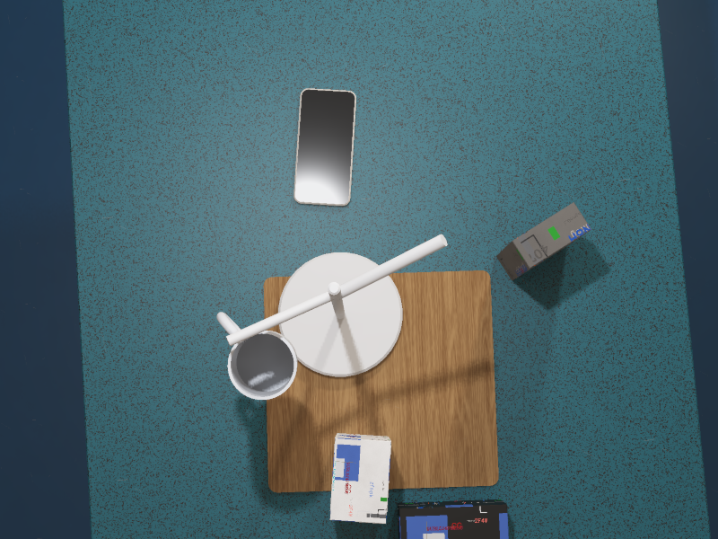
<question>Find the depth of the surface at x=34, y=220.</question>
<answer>Approximately 252 cm</answer>
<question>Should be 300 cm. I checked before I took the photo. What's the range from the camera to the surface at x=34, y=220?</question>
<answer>300 cm</answer>
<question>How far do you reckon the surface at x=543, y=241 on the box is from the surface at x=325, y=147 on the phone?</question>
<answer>Approximately 40 cm</answer>
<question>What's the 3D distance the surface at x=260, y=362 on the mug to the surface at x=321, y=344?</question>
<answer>Approximately 28 cm</answer>
